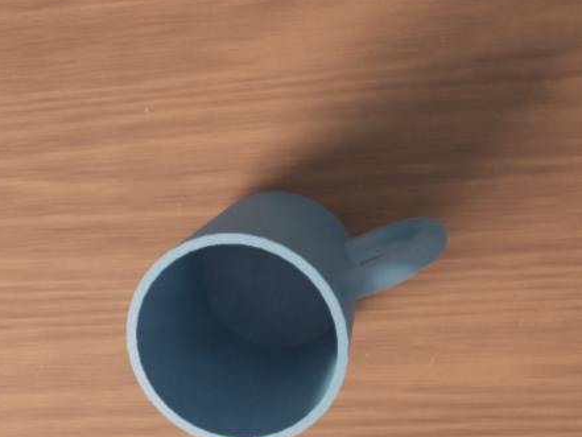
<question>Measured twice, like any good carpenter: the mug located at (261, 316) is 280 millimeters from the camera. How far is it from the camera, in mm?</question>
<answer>280 millimeters</answer>
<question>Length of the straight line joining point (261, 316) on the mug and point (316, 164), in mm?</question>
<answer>around 67 millimeters</answer>
